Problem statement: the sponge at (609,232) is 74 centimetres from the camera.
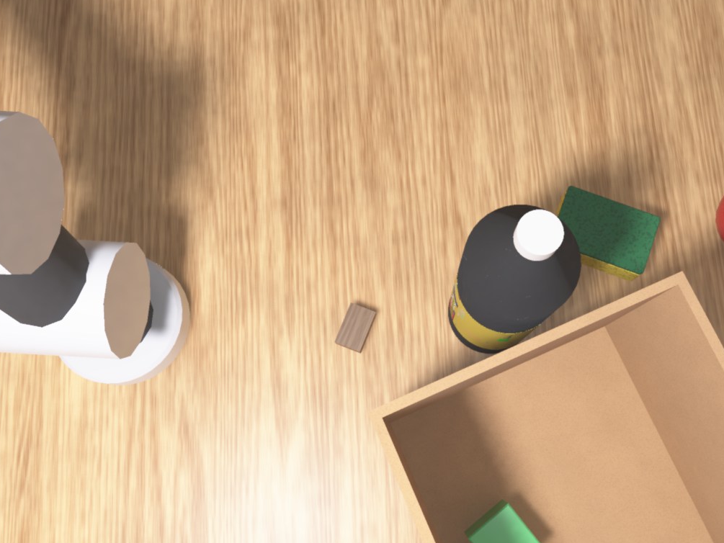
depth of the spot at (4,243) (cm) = 45.7
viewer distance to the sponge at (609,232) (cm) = 74
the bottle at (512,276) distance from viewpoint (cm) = 50.3
